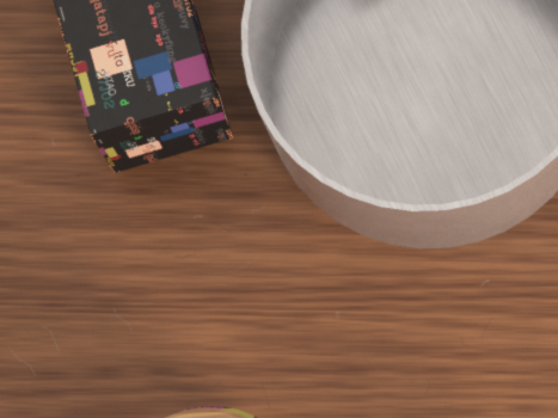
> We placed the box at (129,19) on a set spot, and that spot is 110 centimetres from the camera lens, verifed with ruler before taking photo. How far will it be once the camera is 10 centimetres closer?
It works out to 100 centimetres.
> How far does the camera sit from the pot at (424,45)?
The camera is 116 centimetres from the pot at (424,45).
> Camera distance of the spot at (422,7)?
116 centimetres from the camera.
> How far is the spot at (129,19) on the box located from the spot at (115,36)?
1 centimetre
